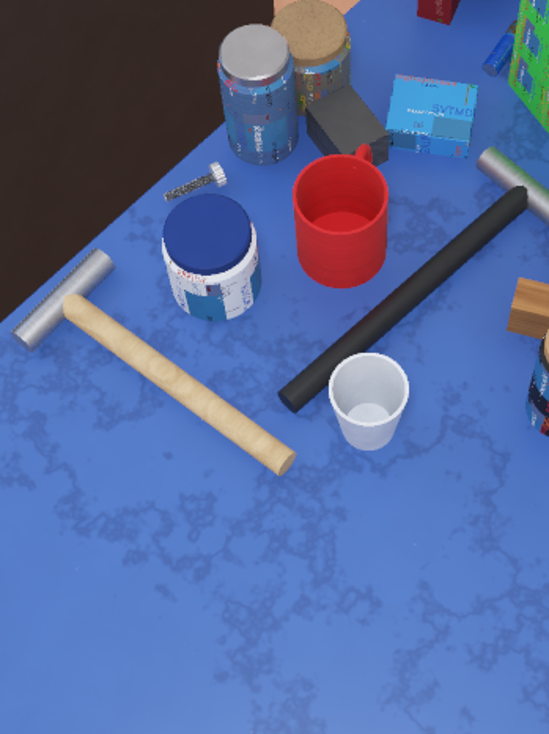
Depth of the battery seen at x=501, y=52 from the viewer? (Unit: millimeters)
approx. 1319 millimeters
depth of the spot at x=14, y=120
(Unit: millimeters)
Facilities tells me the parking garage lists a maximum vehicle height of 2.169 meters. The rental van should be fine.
approx. 1645 millimeters
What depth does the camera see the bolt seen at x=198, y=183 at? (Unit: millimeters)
approx. 1274 millimeters
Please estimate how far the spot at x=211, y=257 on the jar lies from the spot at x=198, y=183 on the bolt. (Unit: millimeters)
approx. 157 millimeters
